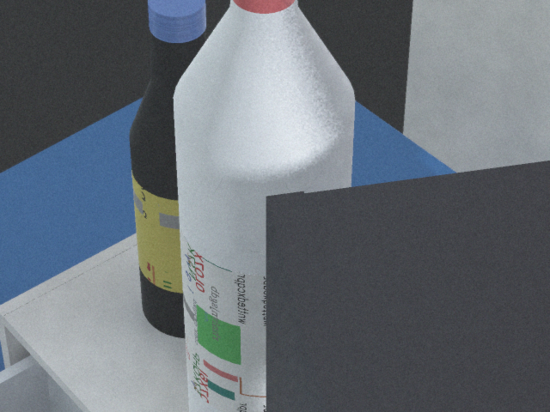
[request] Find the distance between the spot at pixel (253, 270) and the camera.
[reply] 0.819 metres
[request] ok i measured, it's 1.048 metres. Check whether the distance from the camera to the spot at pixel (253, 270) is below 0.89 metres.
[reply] no
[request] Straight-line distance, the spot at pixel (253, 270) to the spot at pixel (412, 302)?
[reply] 0.439 metres
